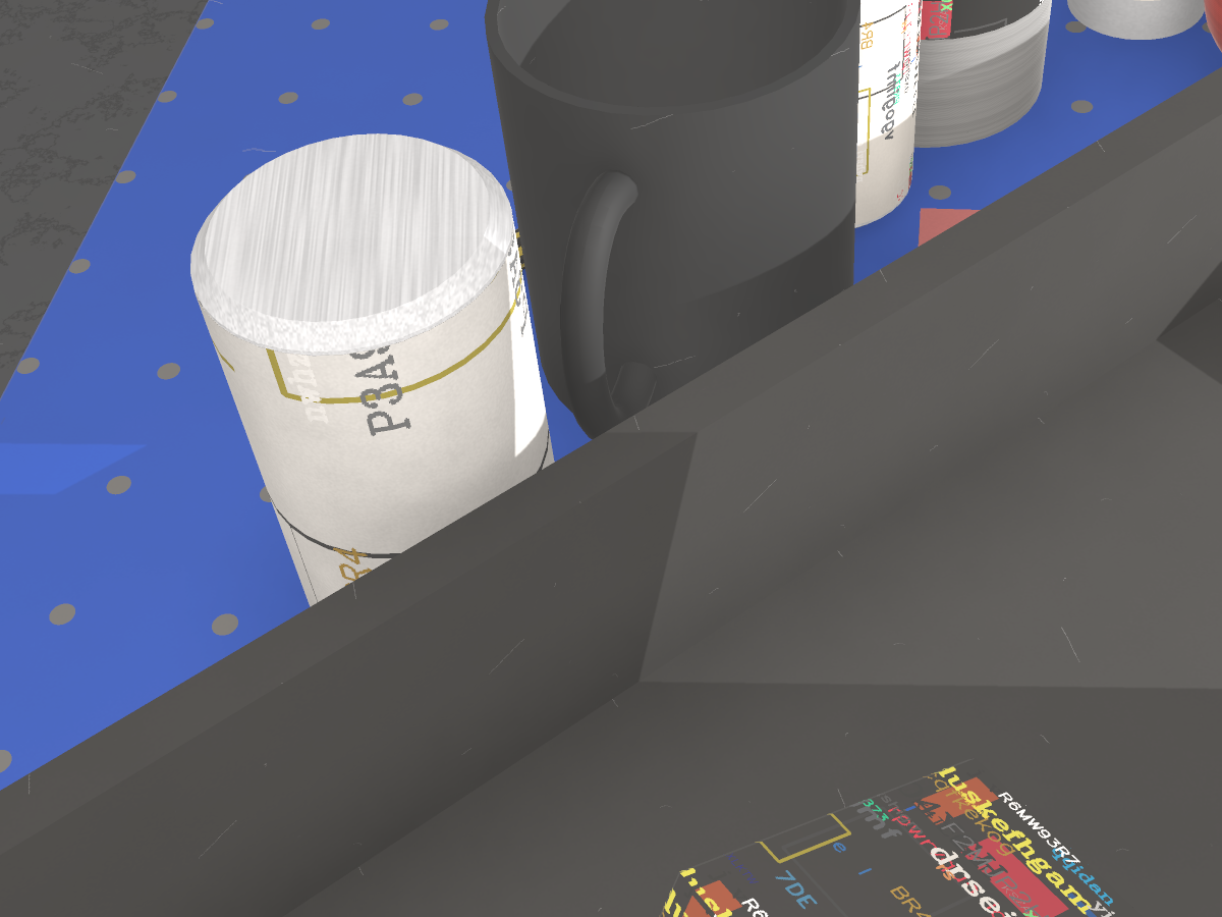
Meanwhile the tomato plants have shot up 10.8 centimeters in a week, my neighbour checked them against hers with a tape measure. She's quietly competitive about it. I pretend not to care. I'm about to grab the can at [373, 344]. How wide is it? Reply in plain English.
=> It measures about 6.4 centimeters.
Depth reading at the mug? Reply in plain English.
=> I'd say 38.4 centimeters.
